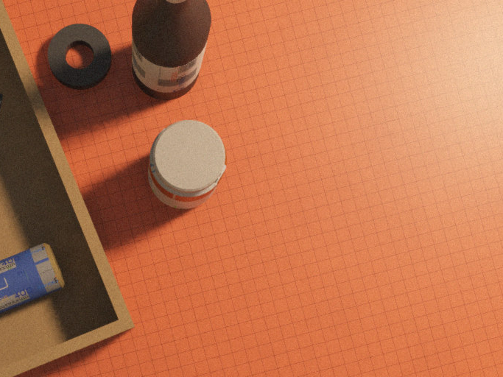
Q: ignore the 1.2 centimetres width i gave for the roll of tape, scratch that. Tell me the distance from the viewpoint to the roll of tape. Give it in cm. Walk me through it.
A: Real size ≈ 6.9 cm
Endpoints: (48, 56), (110, 56)
Size in the image = 110 − 48 = 62 px
Focal length ≈ 1090 px
Depth = focal length × real size / size in the image = 1090 × 6.9 / 62 = 121.3 cm
